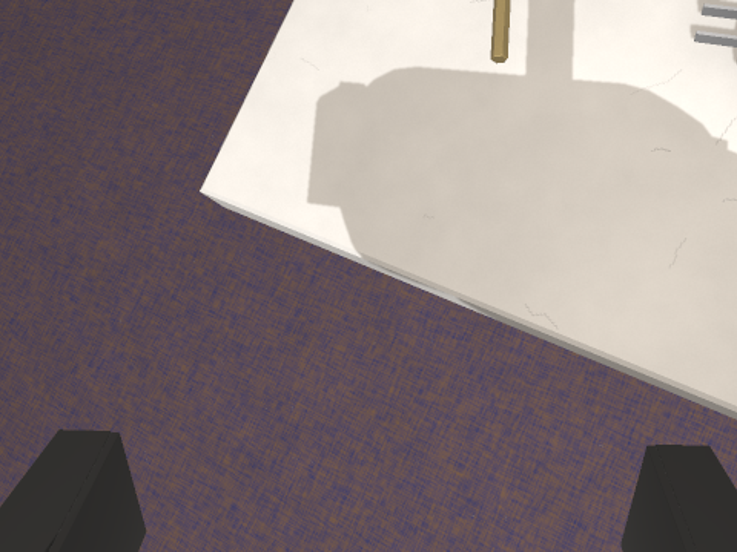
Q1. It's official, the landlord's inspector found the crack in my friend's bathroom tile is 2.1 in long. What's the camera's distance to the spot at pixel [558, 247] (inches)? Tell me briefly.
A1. The spot at pixel [558, 247] is at a depth of 11.8 in.

